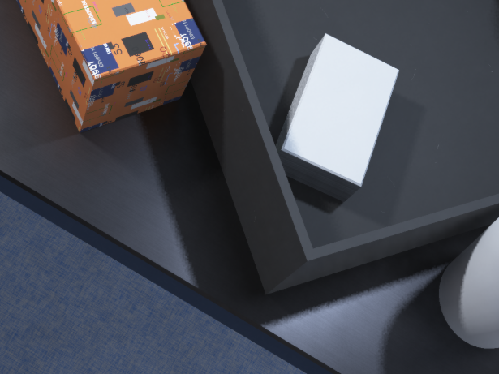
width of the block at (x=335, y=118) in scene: 5.5 centimeters.
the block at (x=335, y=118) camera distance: 55 centimeters.
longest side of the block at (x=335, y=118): 9.2 centimeters.
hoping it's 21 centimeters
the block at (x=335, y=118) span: 9.2 centimeters.
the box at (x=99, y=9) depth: 47.5 centimeters.
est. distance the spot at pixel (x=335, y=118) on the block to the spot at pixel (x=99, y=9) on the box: 15.4 centimeters.
